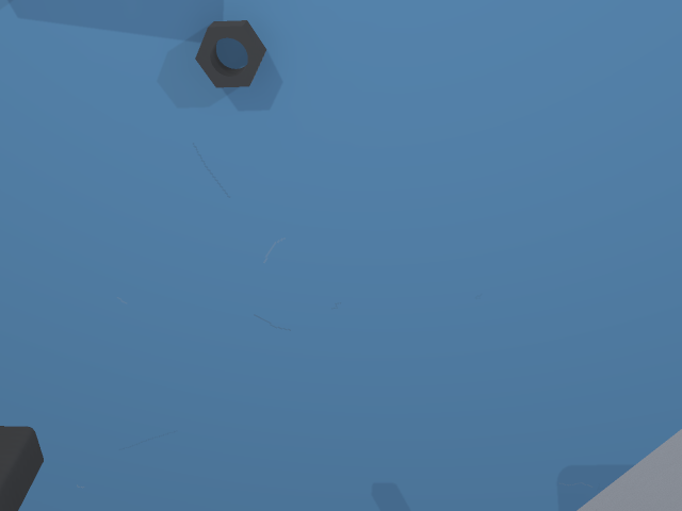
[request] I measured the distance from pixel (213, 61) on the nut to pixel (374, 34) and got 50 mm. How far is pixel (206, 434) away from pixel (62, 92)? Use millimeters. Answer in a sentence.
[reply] The 3D distance between pixel (206, 434) and pixel (62, 92) comes to 158 mm.
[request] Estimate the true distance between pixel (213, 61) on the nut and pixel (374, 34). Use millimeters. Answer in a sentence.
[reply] Taking depth into account, pixel (213, 61) on the nut and pixel (374, 34) are 50 mm apart.
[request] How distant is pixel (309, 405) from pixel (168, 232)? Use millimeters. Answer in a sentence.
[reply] As the crow flies, pixel (168, 232) to pixel (309, 405) is 97 mm.
